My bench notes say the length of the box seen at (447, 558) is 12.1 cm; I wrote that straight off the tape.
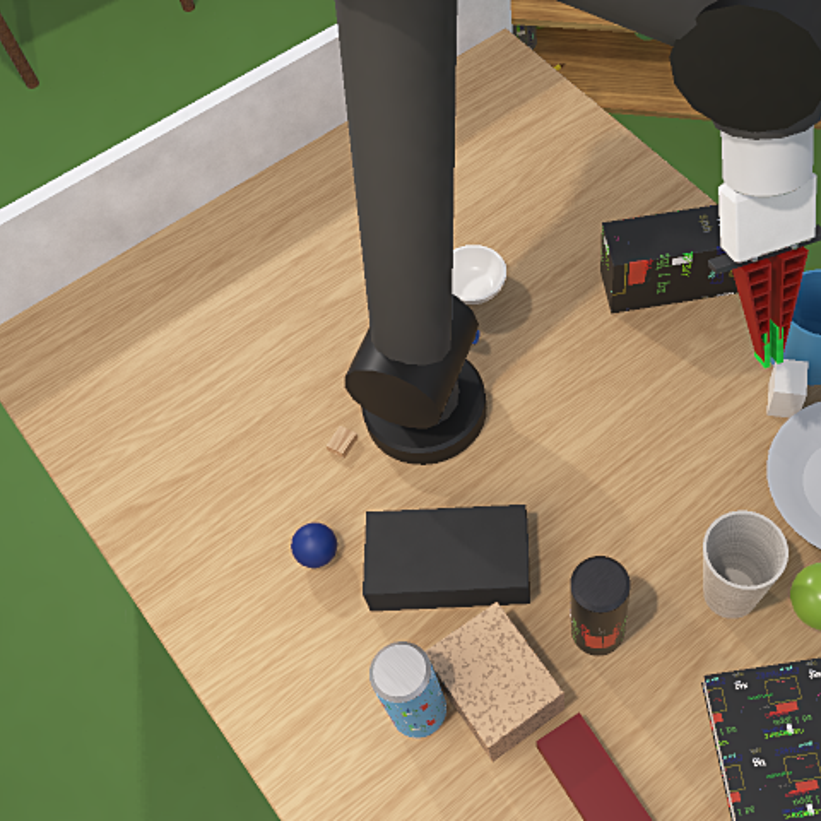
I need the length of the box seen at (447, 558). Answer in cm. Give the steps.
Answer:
Real size = 12.1 cm (your figure)
Answer: 12.1 cm
